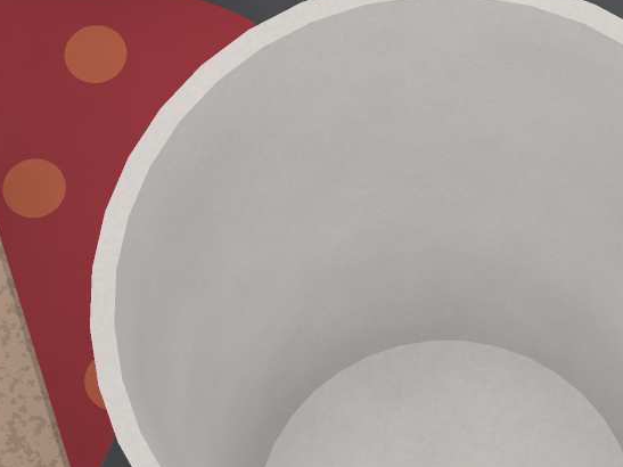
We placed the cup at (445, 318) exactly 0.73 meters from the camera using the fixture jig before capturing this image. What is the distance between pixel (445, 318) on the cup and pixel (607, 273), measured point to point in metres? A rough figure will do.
0.05 meters
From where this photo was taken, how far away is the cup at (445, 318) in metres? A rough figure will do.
0.73 meters
